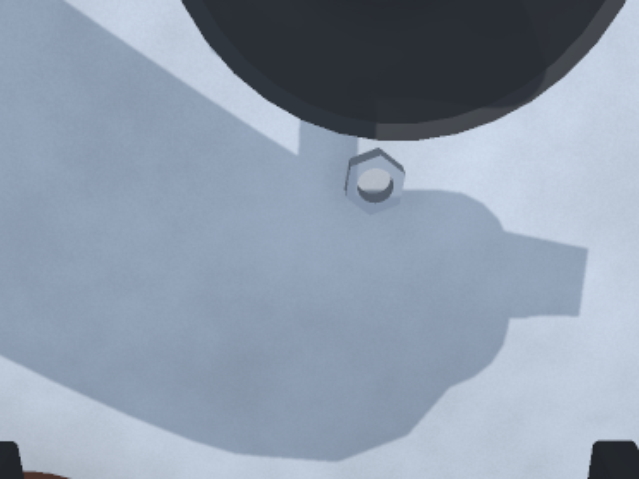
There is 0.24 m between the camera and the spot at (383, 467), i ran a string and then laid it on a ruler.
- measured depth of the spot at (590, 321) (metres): 0.219
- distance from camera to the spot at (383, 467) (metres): 0.24
